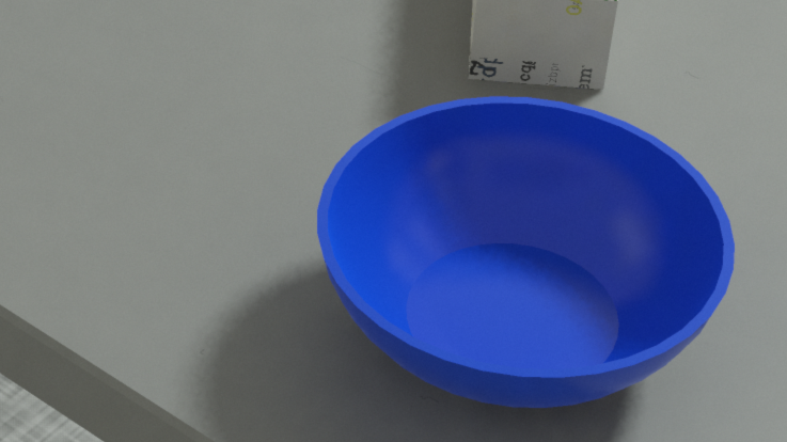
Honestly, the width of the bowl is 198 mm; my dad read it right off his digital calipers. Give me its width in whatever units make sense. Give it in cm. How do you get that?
Actual span = 19.8 cm, as given
So the width is 19.8 cm.
